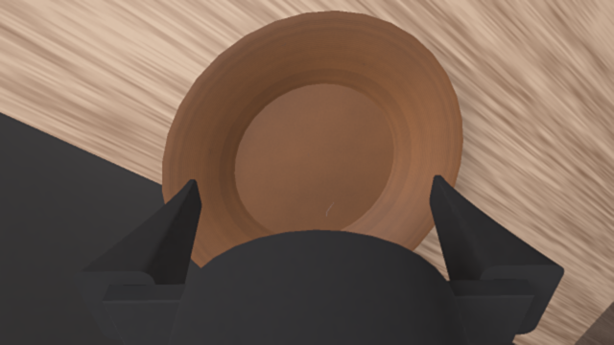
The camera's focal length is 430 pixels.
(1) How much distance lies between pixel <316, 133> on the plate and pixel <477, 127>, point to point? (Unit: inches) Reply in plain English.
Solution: Somewhere around 3.8 inches.
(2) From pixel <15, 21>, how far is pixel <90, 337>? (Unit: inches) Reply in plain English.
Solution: That's roughly 6.2 inches.
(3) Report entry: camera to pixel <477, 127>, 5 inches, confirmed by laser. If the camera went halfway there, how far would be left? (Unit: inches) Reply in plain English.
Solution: That would be 2.5 inches.
